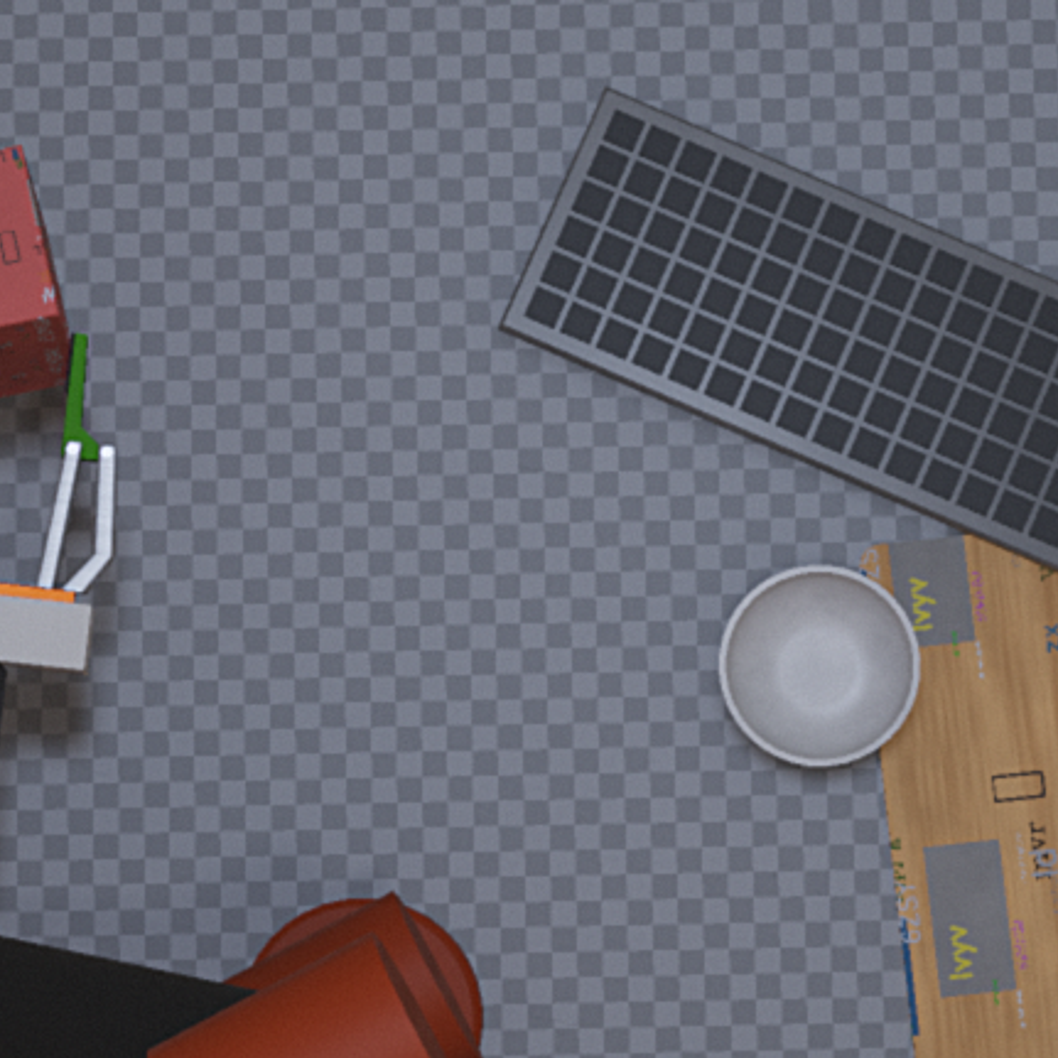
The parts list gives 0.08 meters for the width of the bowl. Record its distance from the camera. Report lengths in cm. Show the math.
True size = 8.0 cm (given)
Opposite edges: (749, 595), (890, 735)
Size in the image = √((890 - 749)² + (735 - 595)²) = 199 px
Focal length ≈ 3530 px
Depth = focal length × true size / size in the image = 3530 × 8.0 / 199 = 141.9 cm
